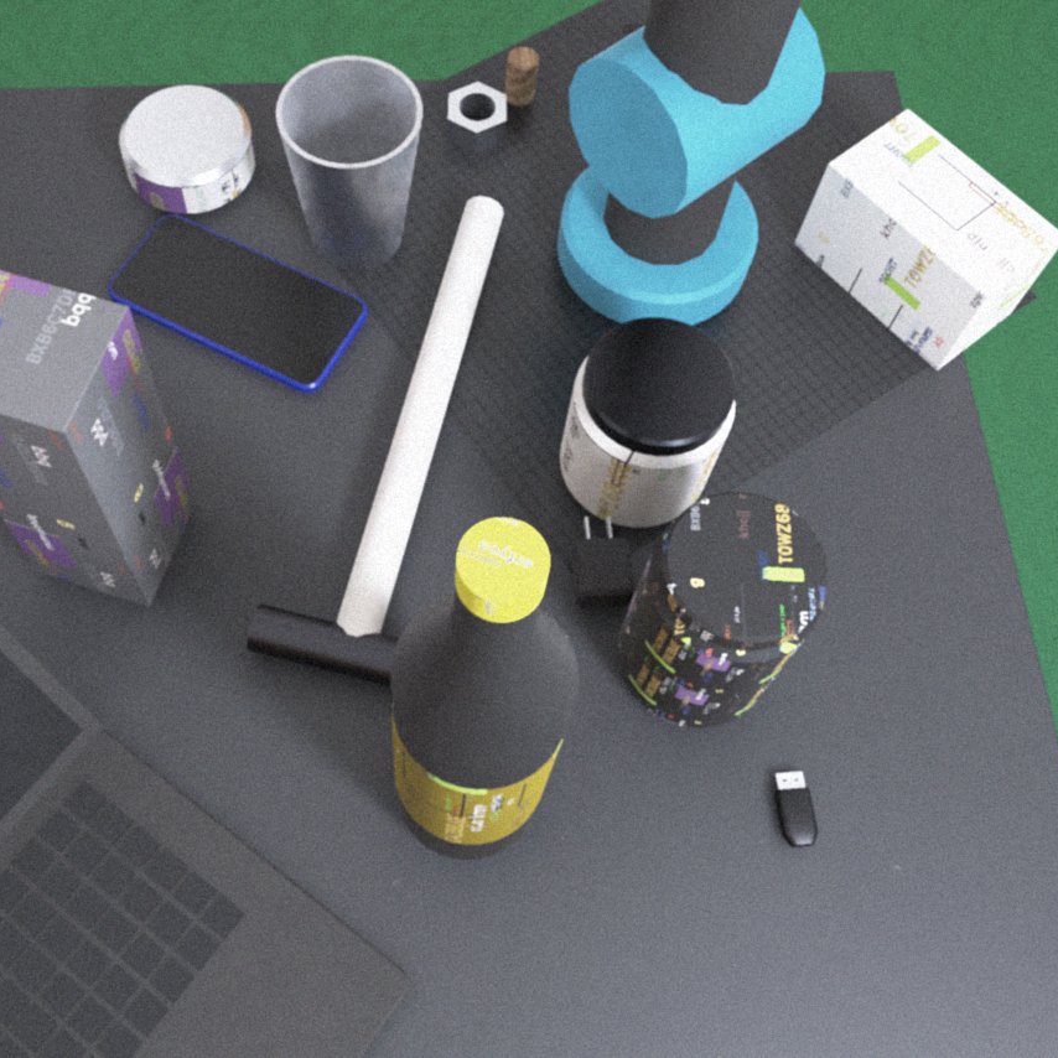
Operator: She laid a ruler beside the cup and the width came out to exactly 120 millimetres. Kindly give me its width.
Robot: 120 millimetres
